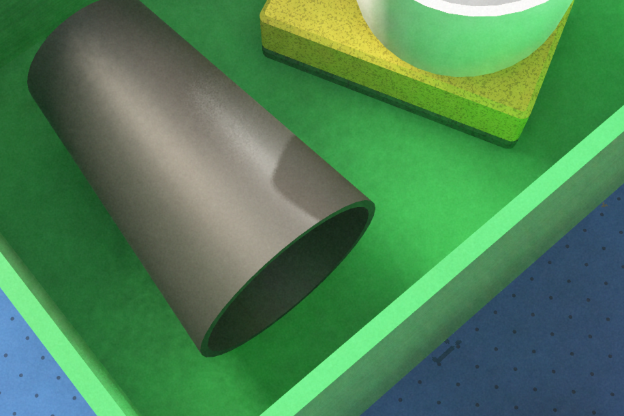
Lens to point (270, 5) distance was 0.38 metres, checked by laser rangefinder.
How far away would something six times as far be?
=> 2.28 metres
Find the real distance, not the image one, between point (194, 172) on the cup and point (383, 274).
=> 0.098 metres
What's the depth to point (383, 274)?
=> 0.374 metres
